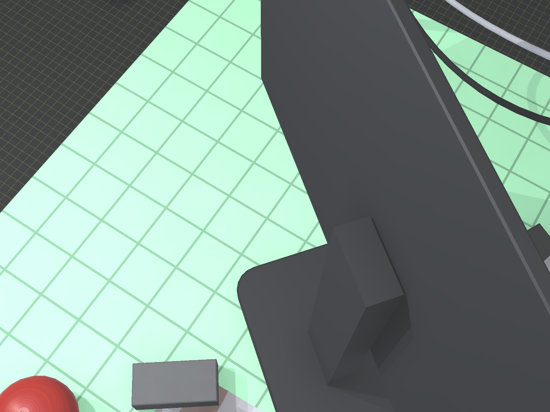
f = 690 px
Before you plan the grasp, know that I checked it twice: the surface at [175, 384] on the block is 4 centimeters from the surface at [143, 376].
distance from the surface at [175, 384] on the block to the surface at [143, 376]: 4 centimeters.
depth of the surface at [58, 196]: 95.9 centimeters.
